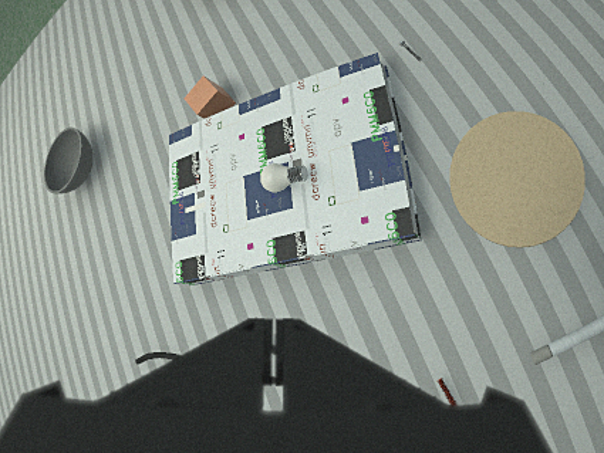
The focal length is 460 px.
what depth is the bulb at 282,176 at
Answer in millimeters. Looks like 341 millimetres.
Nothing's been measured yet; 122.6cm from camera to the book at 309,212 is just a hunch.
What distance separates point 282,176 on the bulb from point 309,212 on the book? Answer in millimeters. 33 millimetres
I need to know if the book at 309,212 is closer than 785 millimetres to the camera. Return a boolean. True
